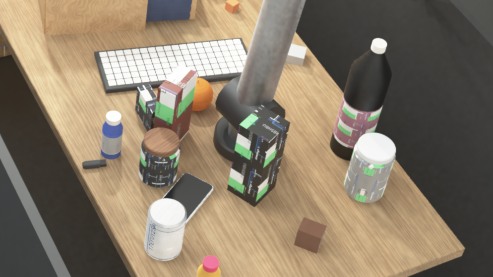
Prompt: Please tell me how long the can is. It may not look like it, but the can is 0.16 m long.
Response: 0.16 m

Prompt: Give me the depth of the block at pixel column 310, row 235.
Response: 2.83 m

